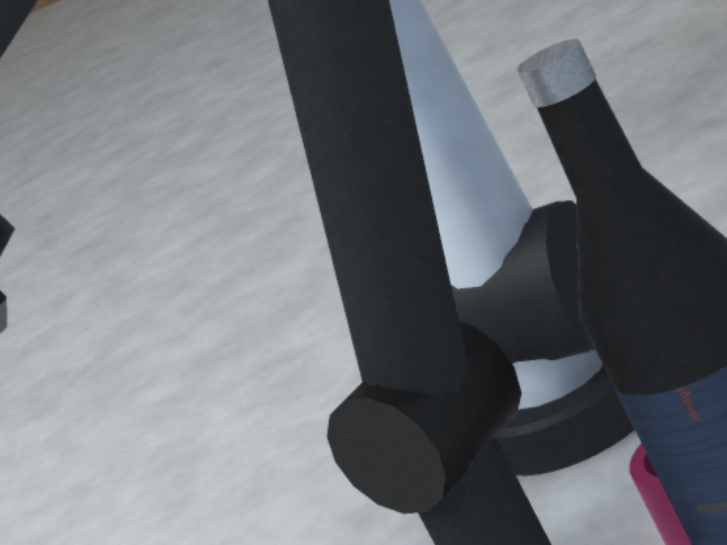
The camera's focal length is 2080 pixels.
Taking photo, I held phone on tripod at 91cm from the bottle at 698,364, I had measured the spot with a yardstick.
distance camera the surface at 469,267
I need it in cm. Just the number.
124.9

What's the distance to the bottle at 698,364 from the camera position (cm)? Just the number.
91

